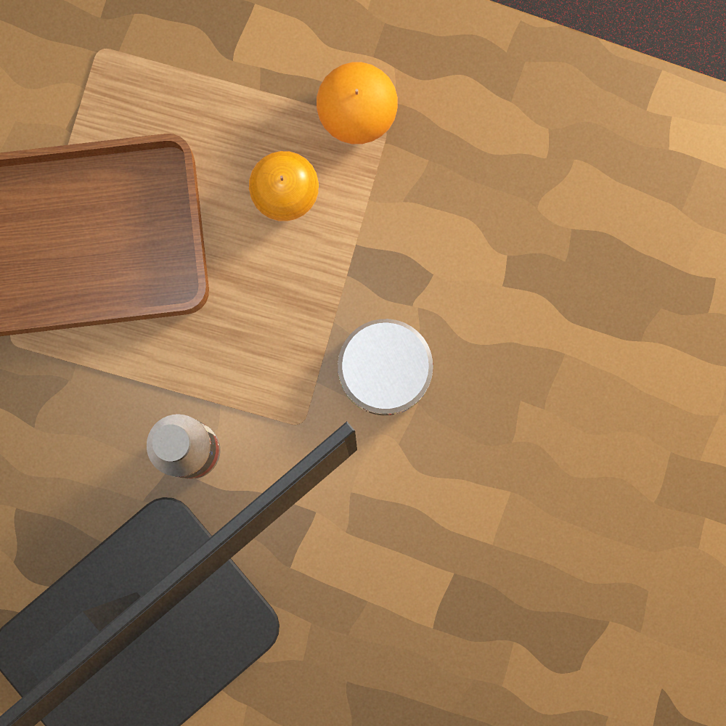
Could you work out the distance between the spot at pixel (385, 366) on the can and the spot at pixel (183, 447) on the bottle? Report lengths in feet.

0.7

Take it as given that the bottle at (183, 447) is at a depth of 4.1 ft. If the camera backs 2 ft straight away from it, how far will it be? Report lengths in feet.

6.1

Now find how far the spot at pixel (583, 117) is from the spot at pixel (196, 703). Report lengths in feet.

2.1

